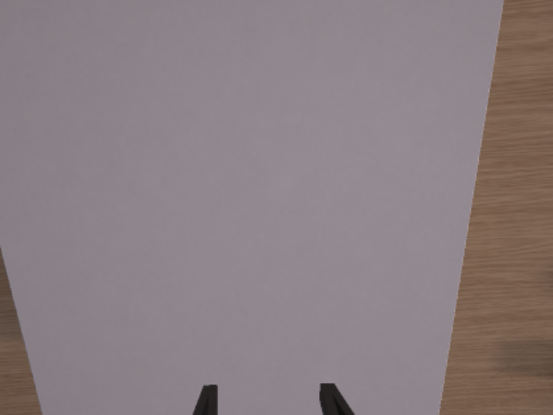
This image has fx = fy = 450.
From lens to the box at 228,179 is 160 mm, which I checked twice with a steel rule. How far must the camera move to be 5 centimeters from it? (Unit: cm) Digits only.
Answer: 11
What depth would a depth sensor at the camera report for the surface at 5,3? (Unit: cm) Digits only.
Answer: 12.8
